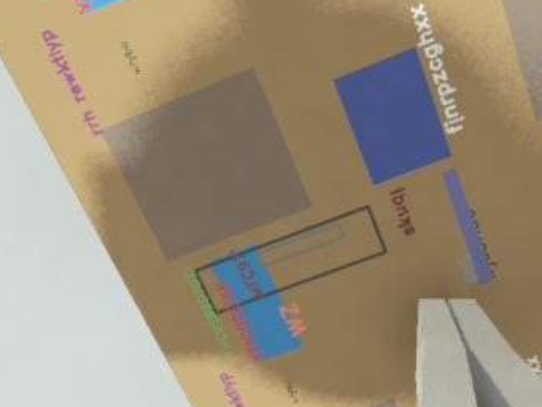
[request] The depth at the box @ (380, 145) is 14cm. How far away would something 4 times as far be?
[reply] 56cm
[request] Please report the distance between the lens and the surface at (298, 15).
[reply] 13.2cm
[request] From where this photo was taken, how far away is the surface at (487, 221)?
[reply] 14.4cm
